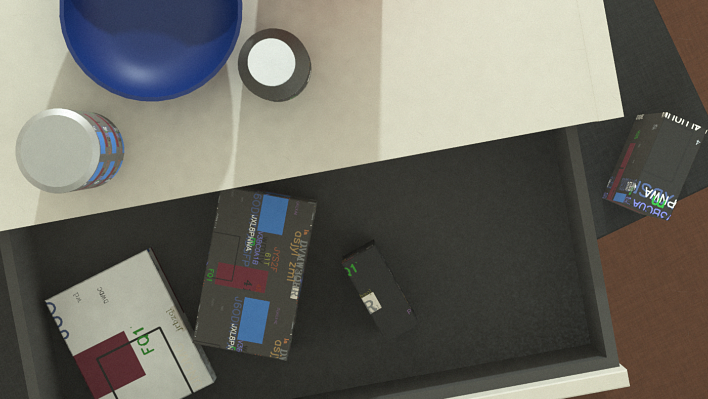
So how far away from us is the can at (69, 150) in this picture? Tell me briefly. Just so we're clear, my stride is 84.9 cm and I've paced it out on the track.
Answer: The camera depth at the can at (69, 150) is 118.8 cm.
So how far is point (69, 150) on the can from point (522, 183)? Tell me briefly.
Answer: Point (69, 150) on the can and point (522, 183) are 41 cm apart.
